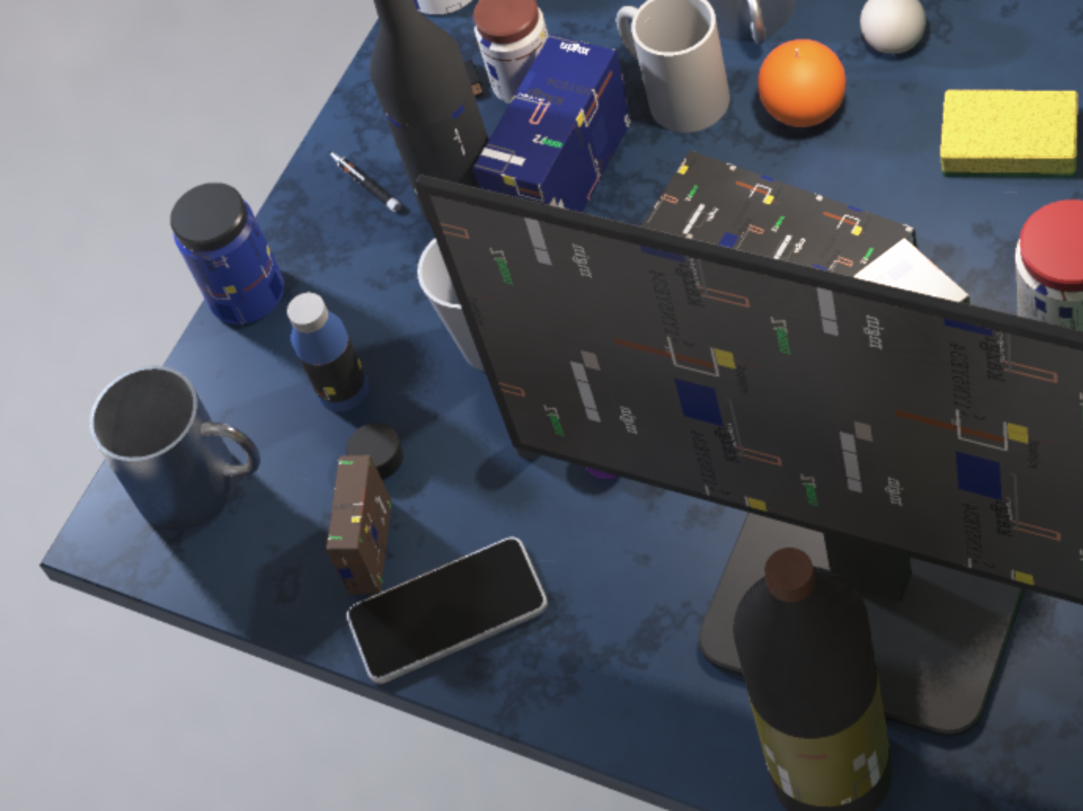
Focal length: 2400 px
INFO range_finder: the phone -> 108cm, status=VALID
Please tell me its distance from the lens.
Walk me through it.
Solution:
Distance from the camera ≈ 108.0 cm, as given
Answer: 108.0 cm
